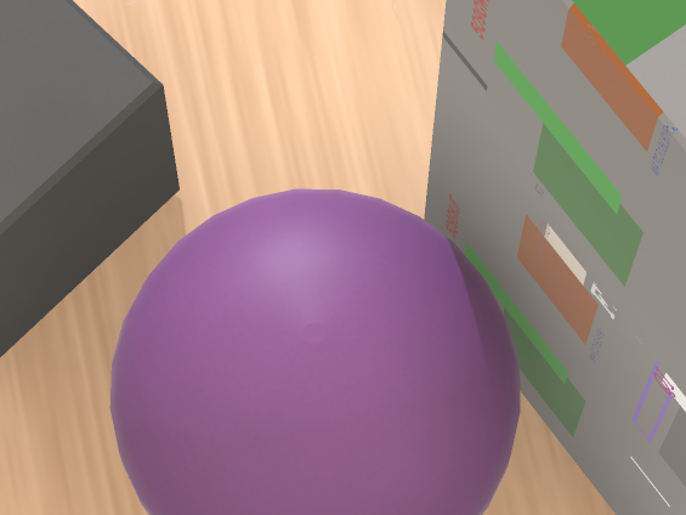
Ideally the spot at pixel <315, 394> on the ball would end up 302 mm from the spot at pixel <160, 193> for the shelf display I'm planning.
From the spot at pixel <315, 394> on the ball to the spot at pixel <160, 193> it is 91 mm.
